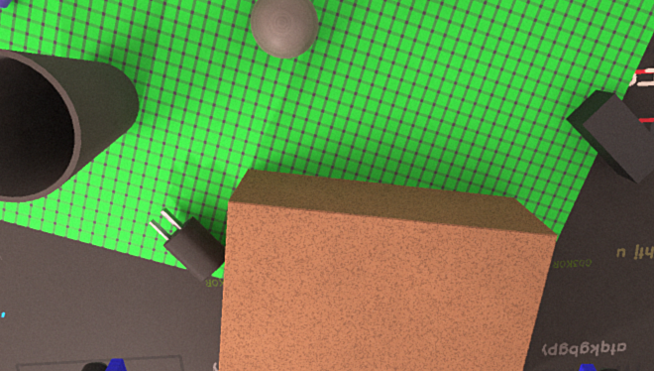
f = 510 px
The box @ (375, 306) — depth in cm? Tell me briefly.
I'd say 31.7 cm.
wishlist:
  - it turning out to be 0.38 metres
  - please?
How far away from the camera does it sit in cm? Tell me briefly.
Estimated at 31.7 cm.
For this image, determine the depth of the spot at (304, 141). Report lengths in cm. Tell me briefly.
Estimated at 36.7 cm.
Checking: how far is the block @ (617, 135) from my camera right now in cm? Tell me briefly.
Somewhere near 33.9 cm.
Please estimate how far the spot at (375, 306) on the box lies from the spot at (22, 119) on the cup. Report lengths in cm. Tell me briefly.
Somewhere around 24.4 cm.
